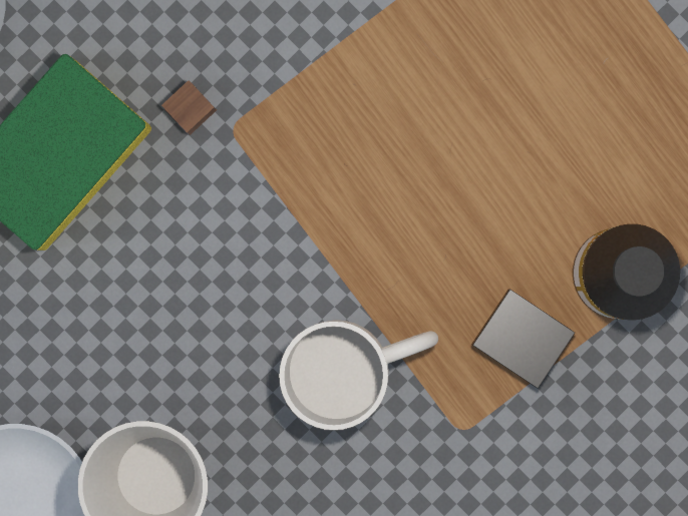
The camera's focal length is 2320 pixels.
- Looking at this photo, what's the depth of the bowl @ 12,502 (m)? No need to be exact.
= 1.5
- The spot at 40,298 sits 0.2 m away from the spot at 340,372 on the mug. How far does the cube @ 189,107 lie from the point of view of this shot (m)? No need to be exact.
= 1.5
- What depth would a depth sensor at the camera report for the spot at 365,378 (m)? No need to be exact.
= 1.5
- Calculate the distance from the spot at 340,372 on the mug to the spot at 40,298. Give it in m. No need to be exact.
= 0.2
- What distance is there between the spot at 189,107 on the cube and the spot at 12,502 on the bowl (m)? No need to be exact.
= 0.3
